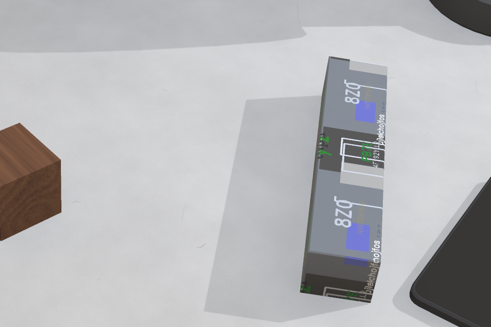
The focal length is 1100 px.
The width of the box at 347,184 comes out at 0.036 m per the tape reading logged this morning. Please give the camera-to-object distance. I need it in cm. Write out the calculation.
Physical span = 3.6 cm (as stated)
Edge pixels: (312, 175), (383, 183)
Span in the image = sqrt((383 - 312)^2 + (183 - 175)^2) = 71 px
Depth = focal length * physical span / span in the image = 1100 * 3.6 / 71 = 55.8 cm
